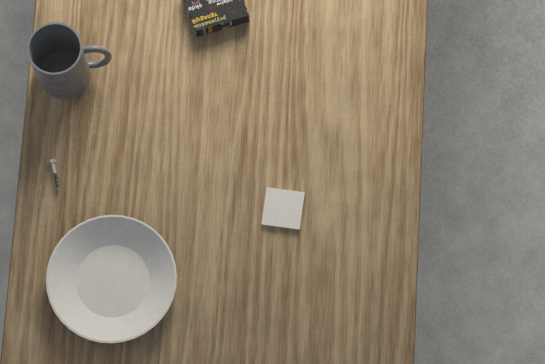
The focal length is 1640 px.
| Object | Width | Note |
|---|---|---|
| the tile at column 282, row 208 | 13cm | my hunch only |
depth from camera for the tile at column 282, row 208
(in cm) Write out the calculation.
Actual size ≈ 5.5 cm
Edge pixels: (264, 206), (301, 211)
Size in the image = √((301 - 264)² + (211 - 206)²) = 37 px
Depth = focal length × actual size / size in the image = 1640 × 5.5 / 37 = 243.8 cm
